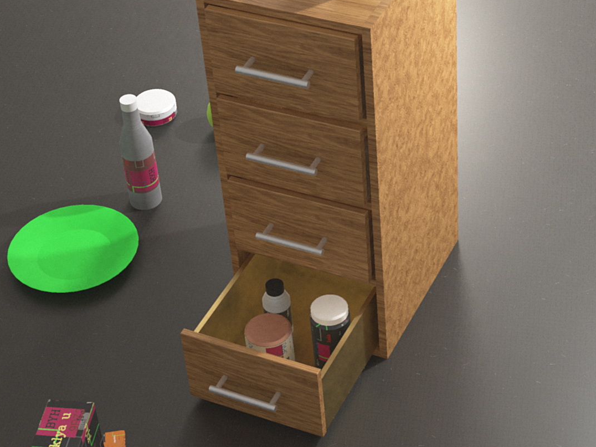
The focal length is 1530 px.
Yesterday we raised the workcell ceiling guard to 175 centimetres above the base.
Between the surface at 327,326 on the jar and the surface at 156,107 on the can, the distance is 82 centimetres.
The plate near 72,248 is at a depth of 275 centimetres.
